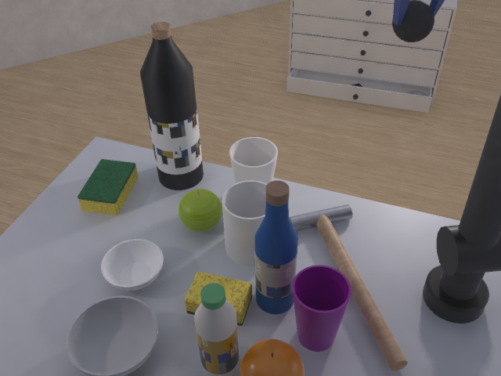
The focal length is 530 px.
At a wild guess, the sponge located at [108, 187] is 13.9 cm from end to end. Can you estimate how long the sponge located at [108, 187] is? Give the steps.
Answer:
Depth: about 99.3 cm
Opposite edges: (94, 212), (121, 161)
Apparent size = sqrt((121 - 94)^2 + (212 - 161)^2) = 58 px
Real size = depth * apparent size / focal length = 99.3 * 58 / 530 = 10.9 cm
